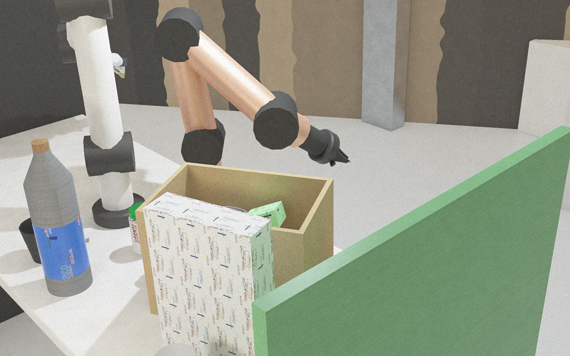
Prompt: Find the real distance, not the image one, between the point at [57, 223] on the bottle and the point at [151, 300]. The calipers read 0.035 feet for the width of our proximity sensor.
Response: about 0.7 feet

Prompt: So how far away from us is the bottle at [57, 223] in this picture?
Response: about 4 feet

